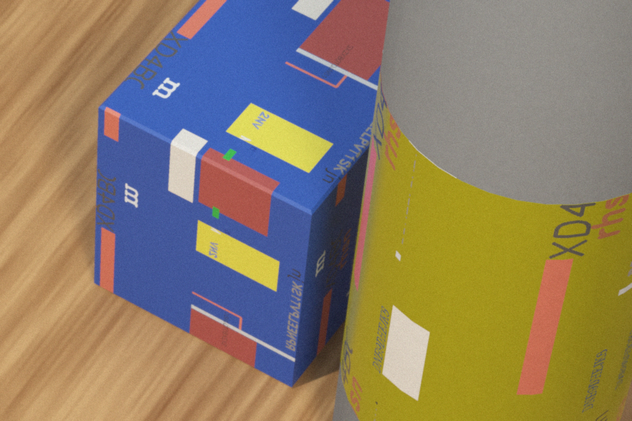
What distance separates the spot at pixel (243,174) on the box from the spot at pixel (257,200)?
0.8 centimeters

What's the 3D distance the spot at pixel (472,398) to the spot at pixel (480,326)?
2.8 centimeters

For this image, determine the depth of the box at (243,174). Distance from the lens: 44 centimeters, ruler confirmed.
44 centimeters

